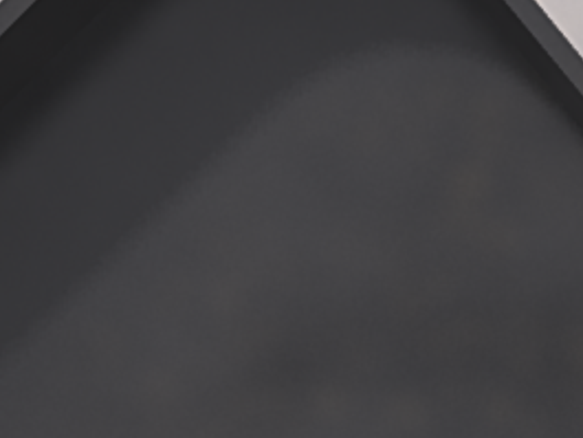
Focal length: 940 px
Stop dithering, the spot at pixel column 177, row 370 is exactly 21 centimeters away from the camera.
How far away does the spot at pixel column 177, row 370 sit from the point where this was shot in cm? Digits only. 21
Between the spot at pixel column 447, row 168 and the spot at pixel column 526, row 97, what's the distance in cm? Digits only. 2.2
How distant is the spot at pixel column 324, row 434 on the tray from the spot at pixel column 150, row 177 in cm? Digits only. 6.7
